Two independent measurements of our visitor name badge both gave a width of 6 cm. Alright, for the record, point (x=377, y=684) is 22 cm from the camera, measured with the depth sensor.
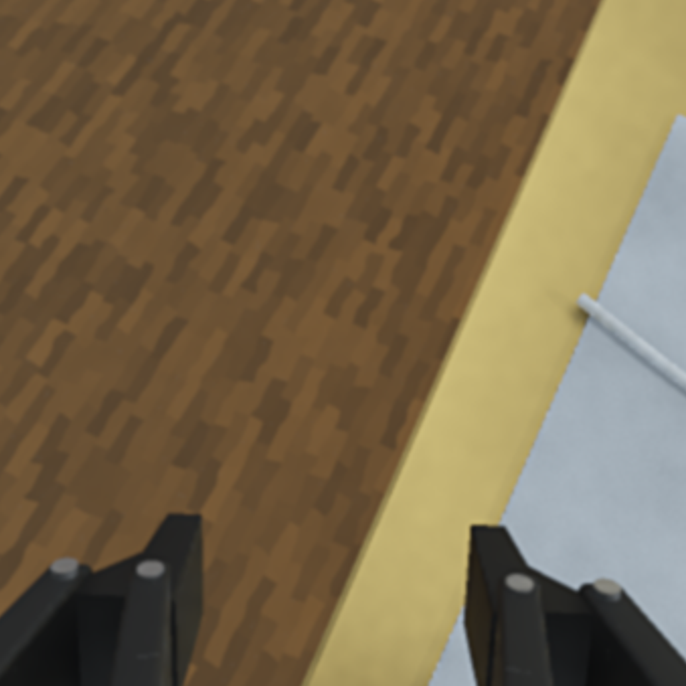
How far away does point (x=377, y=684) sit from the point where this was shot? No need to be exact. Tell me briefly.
Relative to the camera, point (x=377, y=684) sits at a depth of 22 cm.
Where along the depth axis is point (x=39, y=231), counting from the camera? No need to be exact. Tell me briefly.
In camera coordinates, point (x=39, y=231) has a depth of 95 cm.
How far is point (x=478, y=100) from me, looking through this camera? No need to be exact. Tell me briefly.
Along the camera's viewing axis, point (x=478, y=100) is 107 cm out.
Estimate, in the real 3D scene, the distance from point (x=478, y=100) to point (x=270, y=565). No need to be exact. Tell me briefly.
The direct distance between point (x=478, y=100) and point (x=270, y=565) works out to 61 cm.
